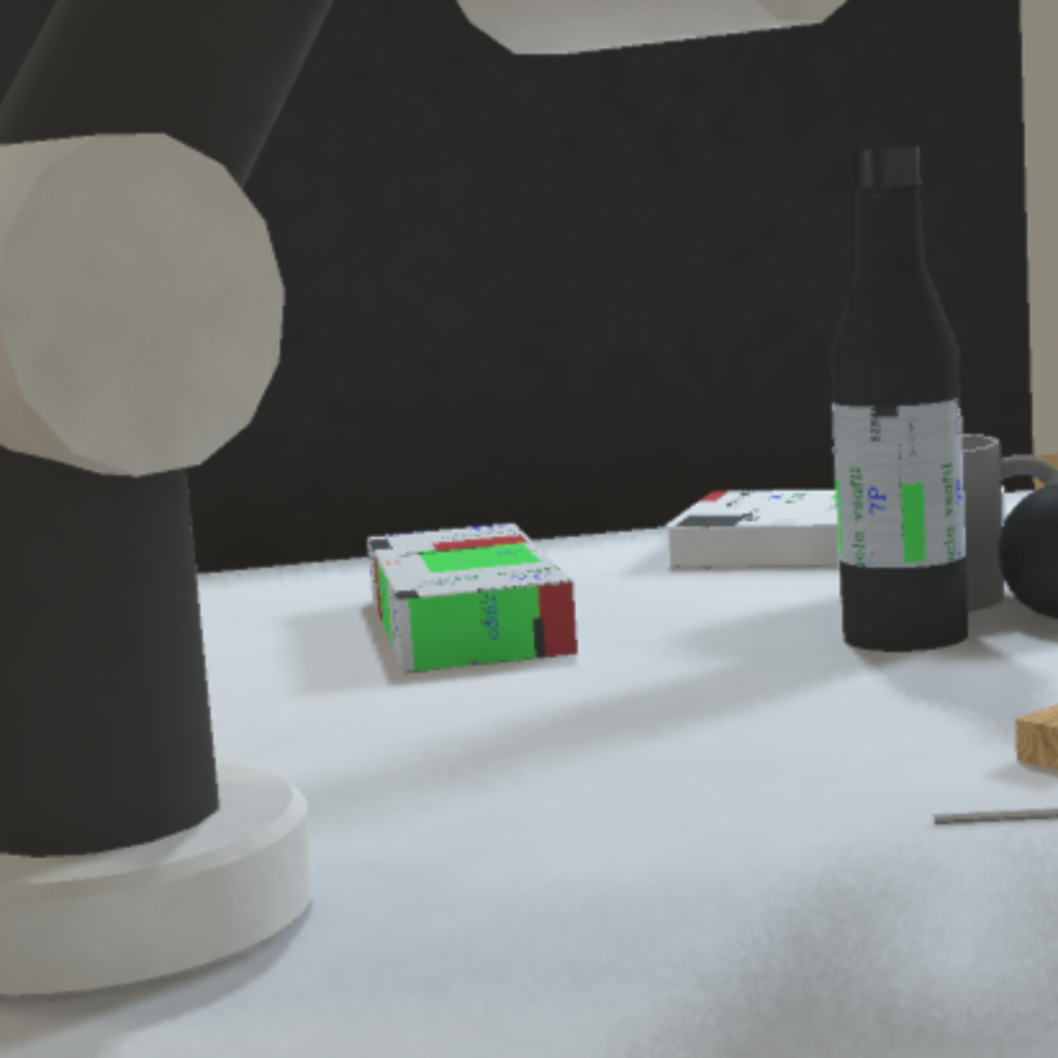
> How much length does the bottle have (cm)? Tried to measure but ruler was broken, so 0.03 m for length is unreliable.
23 cm
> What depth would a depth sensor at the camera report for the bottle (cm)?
88.5 cm
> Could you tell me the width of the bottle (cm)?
5.8 cm
